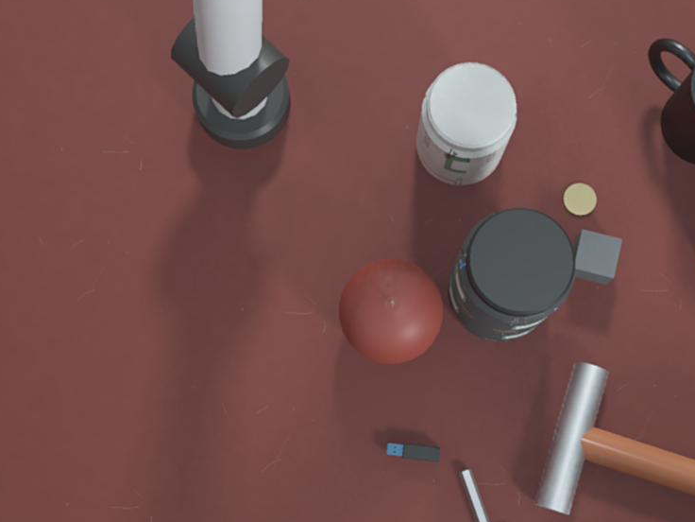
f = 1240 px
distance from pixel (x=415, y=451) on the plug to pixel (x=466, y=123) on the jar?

24.9 cm

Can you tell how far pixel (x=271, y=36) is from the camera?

100.4 cm

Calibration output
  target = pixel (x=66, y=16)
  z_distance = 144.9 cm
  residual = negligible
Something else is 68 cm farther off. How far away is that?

212.9 cm

